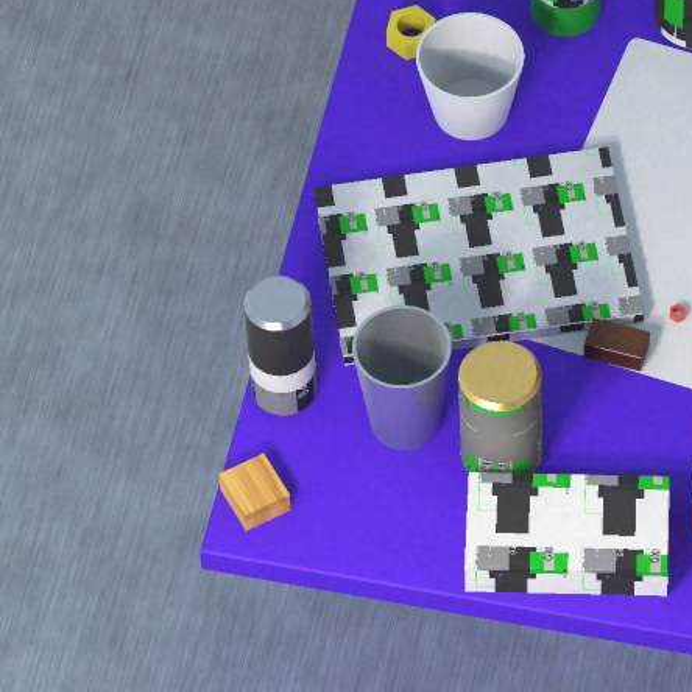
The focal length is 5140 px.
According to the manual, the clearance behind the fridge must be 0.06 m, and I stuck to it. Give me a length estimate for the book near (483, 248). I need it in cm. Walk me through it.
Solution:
Distance ≈ 426.2 cm
Opposite edges: (329, 276), (625, 234)
Apparent size = √((625 − 329)² + (276 − 234)²) = 299 px
Actual size = distance × apparent size ÷ focal length = 426.2 × 299 ÷ 5140 = 24.8 cm
